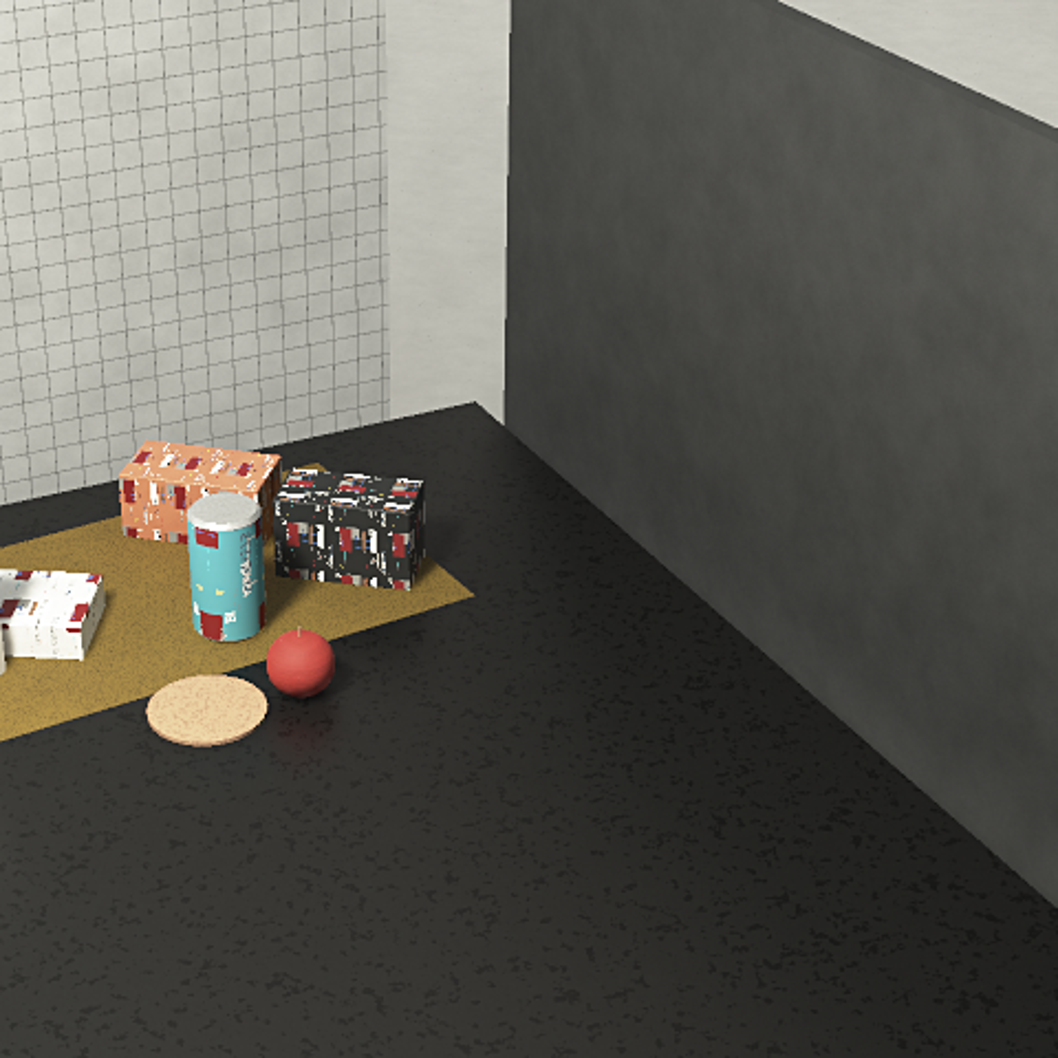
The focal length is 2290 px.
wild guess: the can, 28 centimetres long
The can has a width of 6 centimetres.
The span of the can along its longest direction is 13 centimetres.
